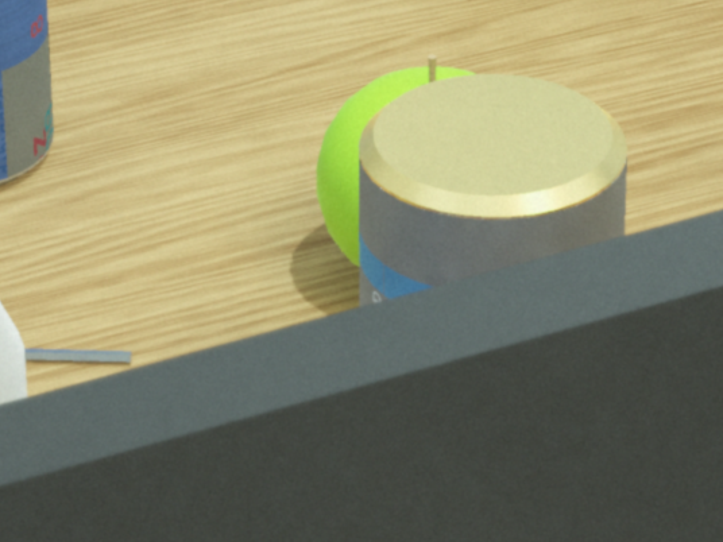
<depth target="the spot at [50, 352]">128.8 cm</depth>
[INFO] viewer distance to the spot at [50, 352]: 128.8 cm
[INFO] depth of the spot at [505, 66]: 143.9 cm
